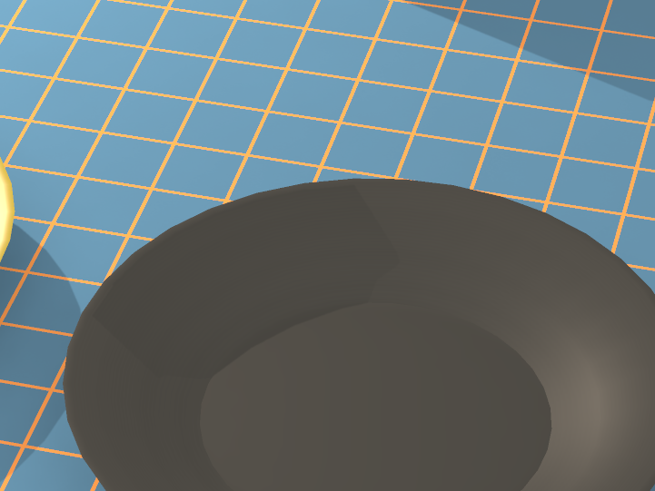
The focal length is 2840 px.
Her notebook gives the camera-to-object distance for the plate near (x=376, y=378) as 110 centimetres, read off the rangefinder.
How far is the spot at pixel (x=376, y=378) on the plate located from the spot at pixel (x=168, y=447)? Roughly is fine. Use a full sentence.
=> The straight-line distance between the spot at pixel (x=376, y=378) on the plate and the spot at pixel (x=168, y=447) is 9 centimetres.
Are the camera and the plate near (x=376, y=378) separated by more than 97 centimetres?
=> yes
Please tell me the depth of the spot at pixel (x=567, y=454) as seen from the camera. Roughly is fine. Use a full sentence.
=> The camera is separated from the spot at pixel (x=567, y=454) by 106 centimetres.
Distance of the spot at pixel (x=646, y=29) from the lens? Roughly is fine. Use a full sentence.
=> The camera sees the spot at pixel (x=646, y=29) at a depth of 129 centimetres.
